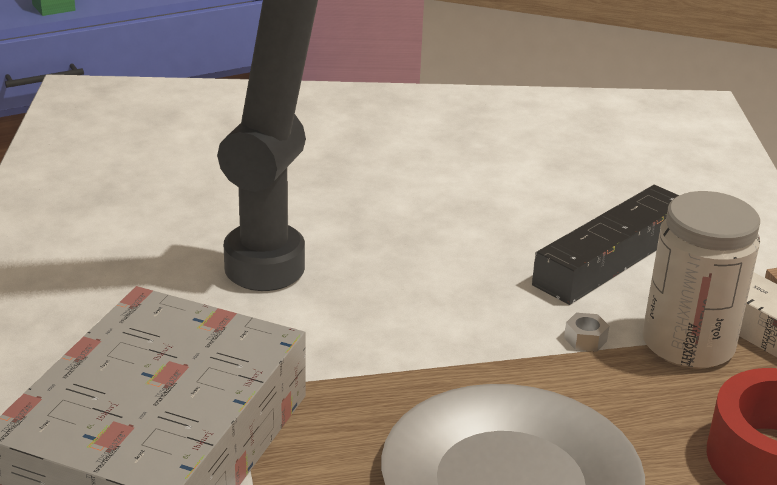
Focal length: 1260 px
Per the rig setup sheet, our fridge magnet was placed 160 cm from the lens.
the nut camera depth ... 107 cm
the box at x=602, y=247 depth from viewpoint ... 115 cm
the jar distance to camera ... 101 cm
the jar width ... 8 cm
